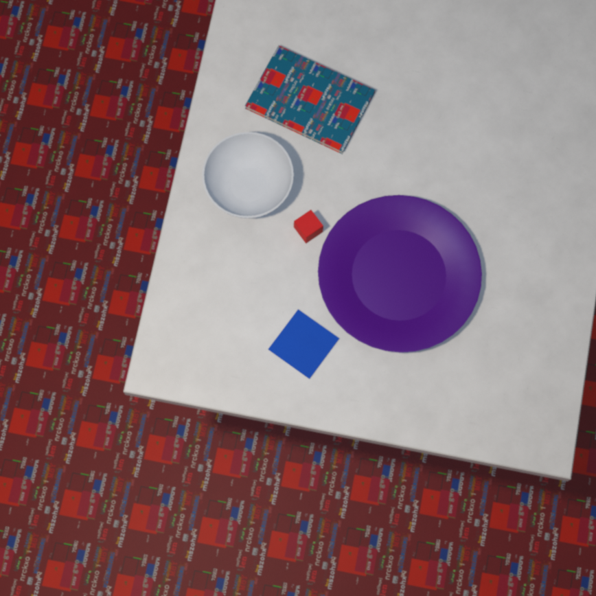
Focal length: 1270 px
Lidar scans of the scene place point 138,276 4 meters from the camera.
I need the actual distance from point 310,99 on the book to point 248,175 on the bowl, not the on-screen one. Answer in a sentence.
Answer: I get 0.23 meters.
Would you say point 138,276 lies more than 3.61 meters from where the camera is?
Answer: Yes
